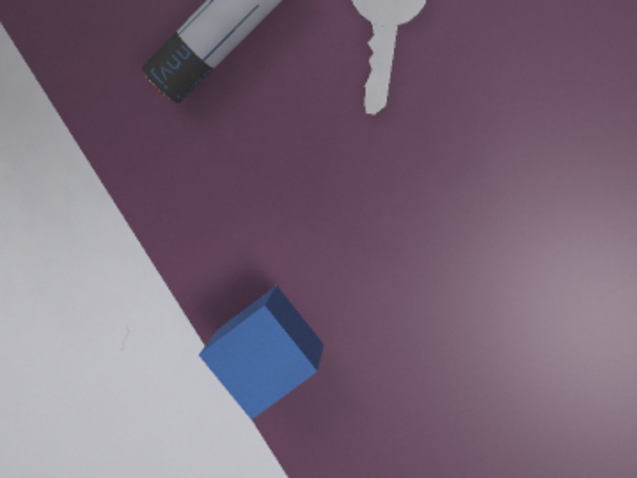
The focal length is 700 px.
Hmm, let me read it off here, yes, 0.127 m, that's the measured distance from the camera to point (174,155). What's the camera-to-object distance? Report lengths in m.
0.127
